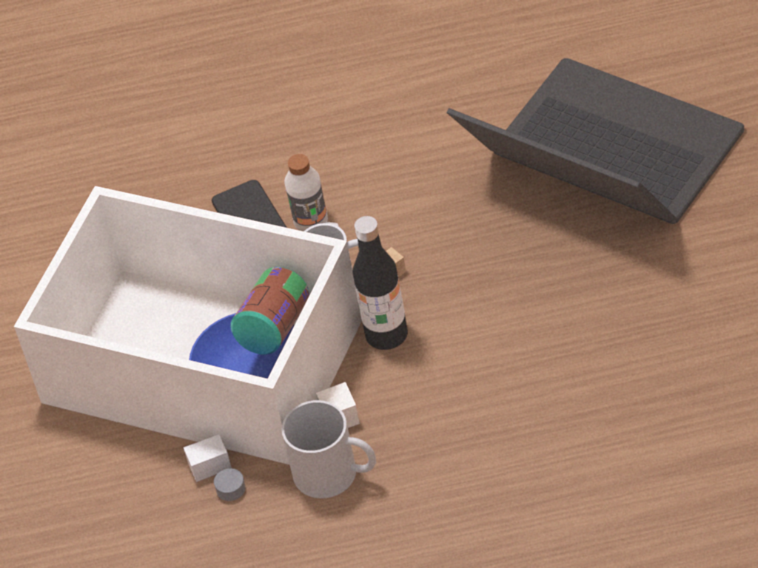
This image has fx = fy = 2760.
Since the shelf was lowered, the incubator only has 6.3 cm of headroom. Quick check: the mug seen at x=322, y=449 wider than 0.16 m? No.
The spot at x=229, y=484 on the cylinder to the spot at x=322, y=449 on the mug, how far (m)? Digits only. 0.16
